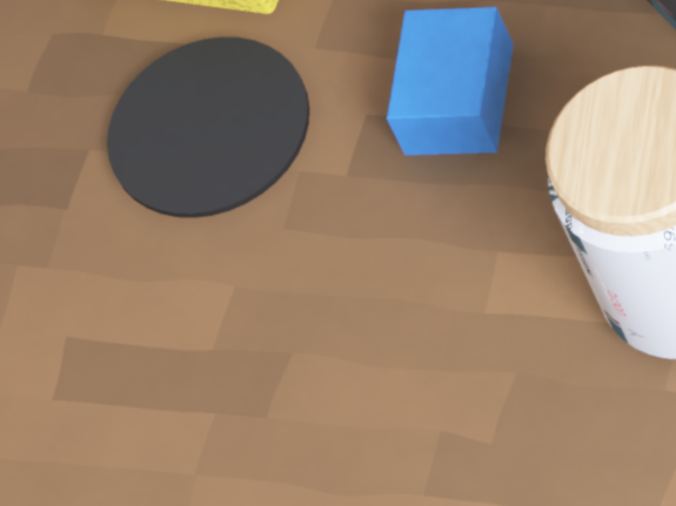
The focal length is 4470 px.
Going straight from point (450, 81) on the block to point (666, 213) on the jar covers 20 cm.
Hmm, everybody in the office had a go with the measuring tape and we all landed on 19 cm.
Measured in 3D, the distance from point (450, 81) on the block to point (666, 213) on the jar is 19 cm.
